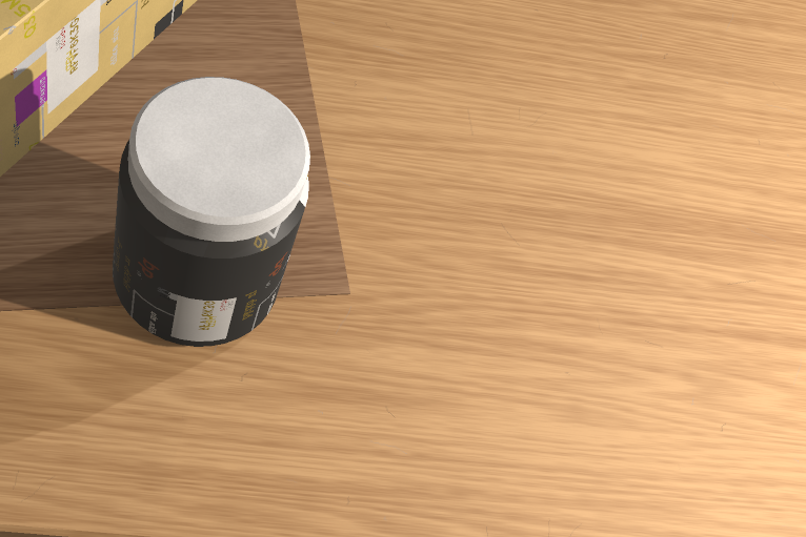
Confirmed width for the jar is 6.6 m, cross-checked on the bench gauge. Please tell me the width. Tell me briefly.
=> I think there's been a mix-up: it looks like 6.6 cm, not 6.6 m.
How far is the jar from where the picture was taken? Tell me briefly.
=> Roughly 40.2 cm.
